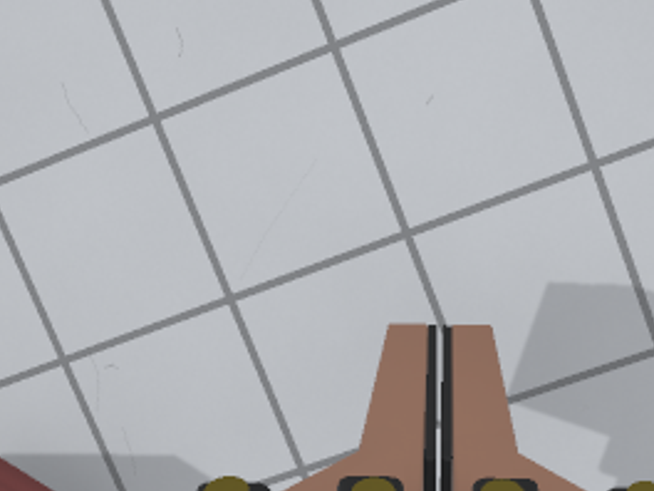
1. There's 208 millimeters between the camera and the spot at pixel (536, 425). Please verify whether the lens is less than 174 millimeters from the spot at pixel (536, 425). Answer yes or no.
No
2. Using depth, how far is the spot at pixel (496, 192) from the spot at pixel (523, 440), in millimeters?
54
